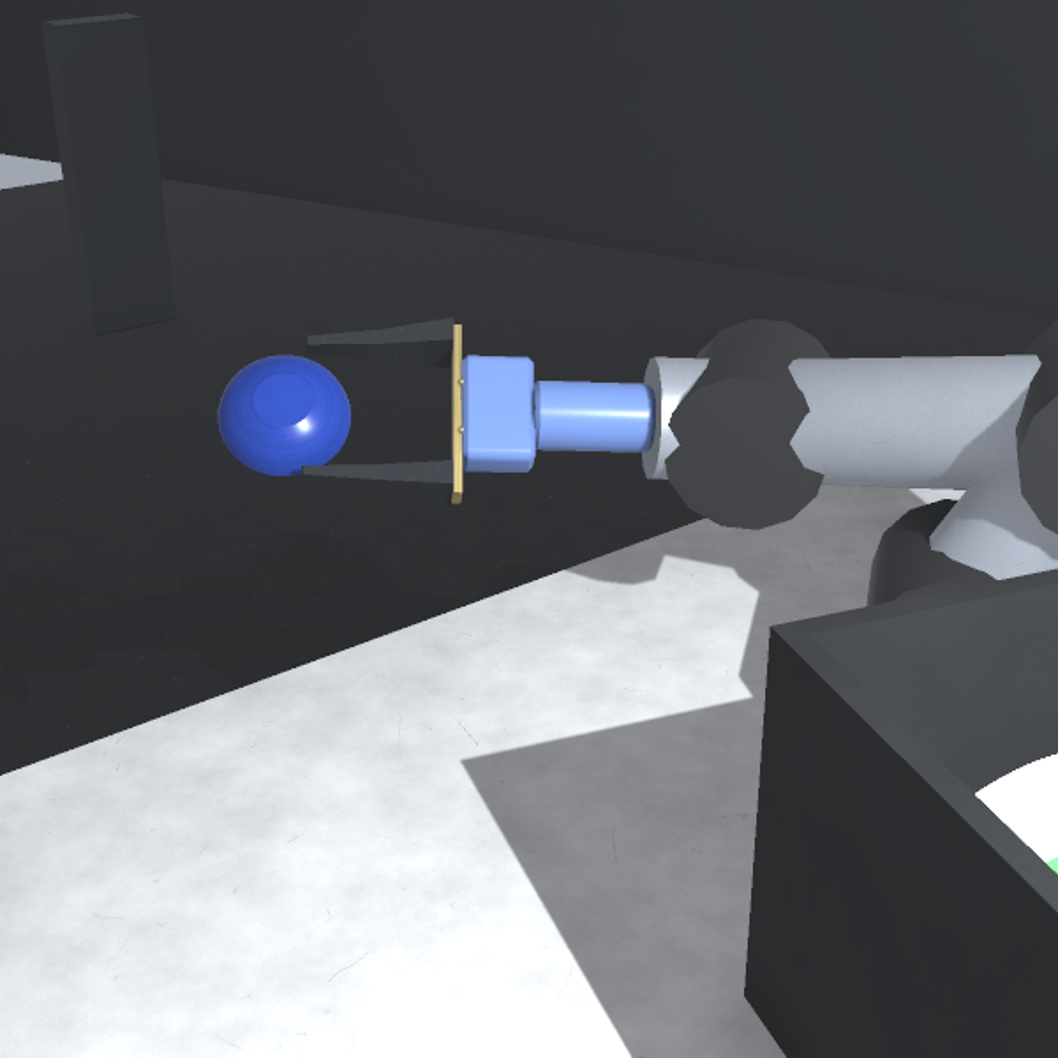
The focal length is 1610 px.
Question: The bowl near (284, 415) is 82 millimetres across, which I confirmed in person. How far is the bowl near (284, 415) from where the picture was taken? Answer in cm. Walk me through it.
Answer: True size ≈ 8.2 cm (as stated)
Opposite edges: (219, 415), (350, 415)
Apparent size = 350 − 219 = 131 px
Distance from the camera = focal length × true size ÷ apparent size = 1610 × 8.2 ÷ 131 = 100.8 cm
